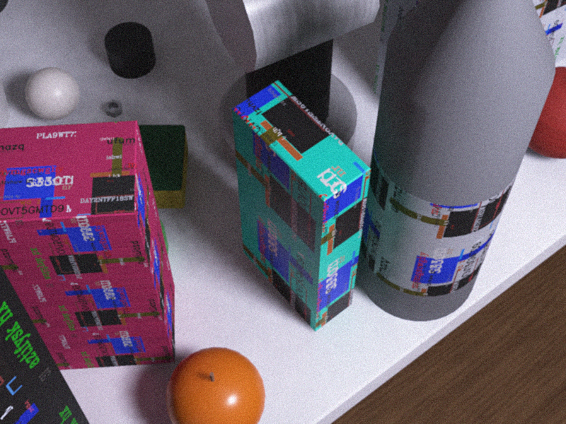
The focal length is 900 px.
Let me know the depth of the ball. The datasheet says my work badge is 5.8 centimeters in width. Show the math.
Physical span ~ 4.2 cm
Opposite edges: (25, 93), (79, 93)
Span in the image = 79 - 25 = 54 px
Distance from the camera = focal length * physical span / span in the image = 900 * 4.2 / 54 = 70.0 cm
